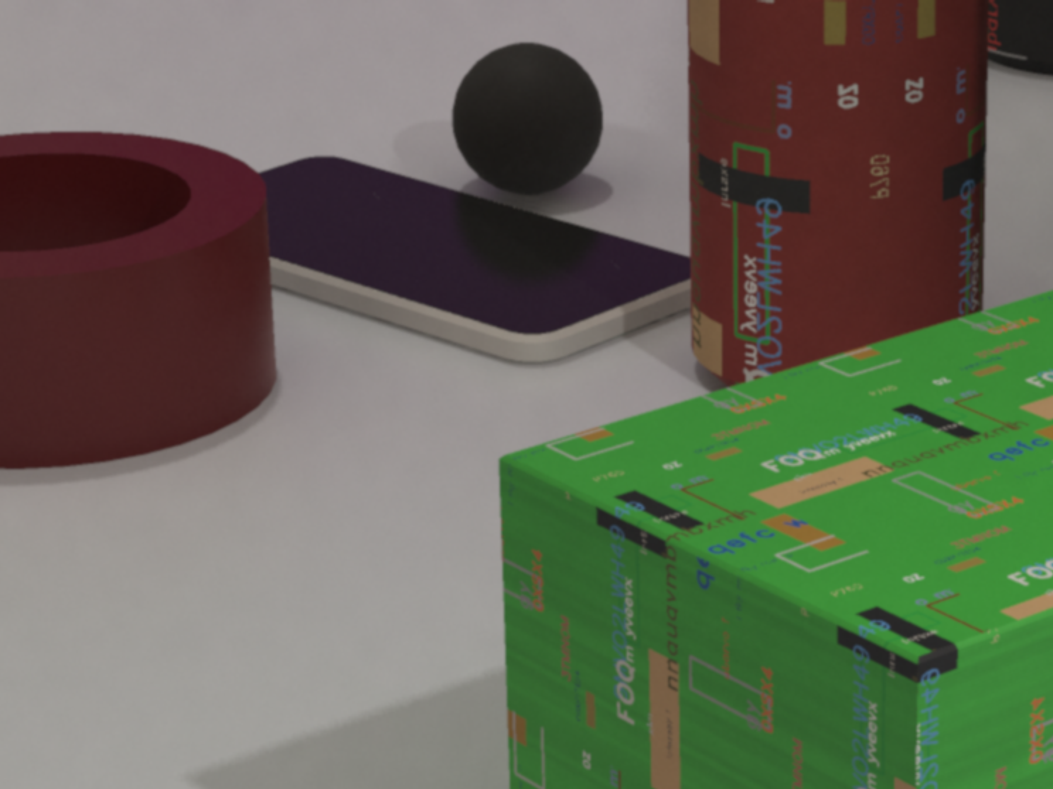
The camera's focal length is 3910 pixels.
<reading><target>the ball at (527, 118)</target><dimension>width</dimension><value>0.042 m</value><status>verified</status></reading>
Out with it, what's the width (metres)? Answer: 0.042 m
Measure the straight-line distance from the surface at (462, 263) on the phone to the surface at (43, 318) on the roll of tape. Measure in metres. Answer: around 0.154 m
